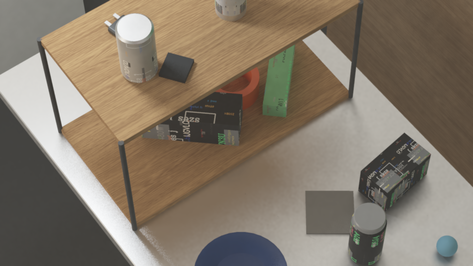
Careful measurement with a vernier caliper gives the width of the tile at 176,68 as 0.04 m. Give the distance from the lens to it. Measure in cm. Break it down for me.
Real size = 4.0 cm (from the question)
Edge pixels: (162, 64), (189, 71)
Size in pixels = √((189 - 162)² + (71 - 64)²) = 28 px
Focal length ≈ 1320 px
Depth = focal length × real size / size in pixels = 1320 × 4.0 / 28 = 188.6 cm
